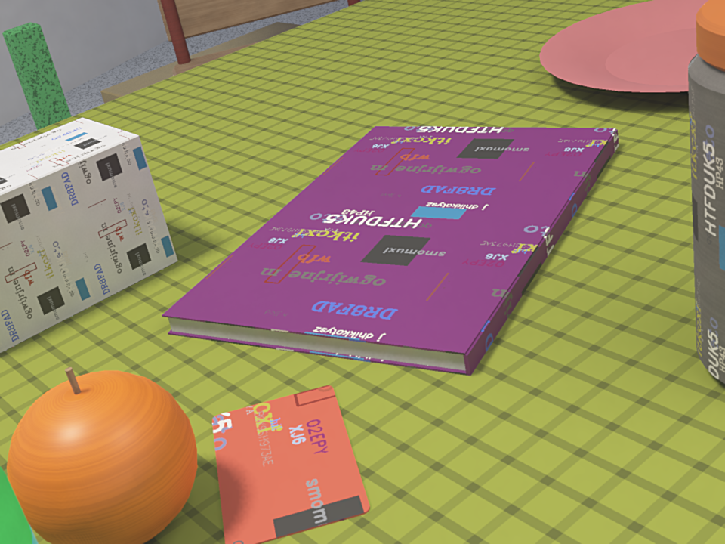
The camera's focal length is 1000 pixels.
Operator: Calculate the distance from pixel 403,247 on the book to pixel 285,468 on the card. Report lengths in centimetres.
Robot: ~16 cm.
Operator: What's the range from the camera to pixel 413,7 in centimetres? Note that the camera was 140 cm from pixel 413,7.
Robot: 140 cm.
